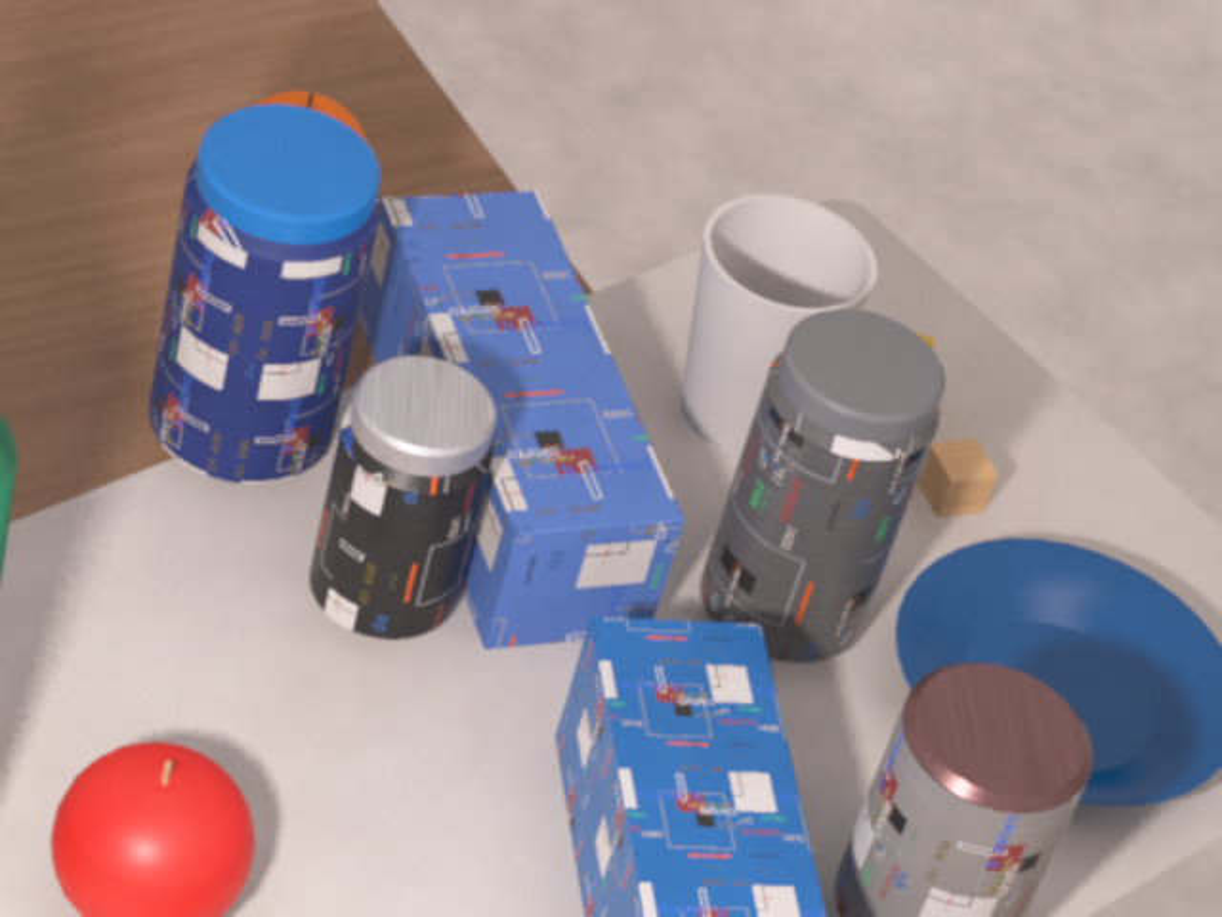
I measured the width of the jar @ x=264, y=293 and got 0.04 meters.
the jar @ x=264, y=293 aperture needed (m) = 0.04
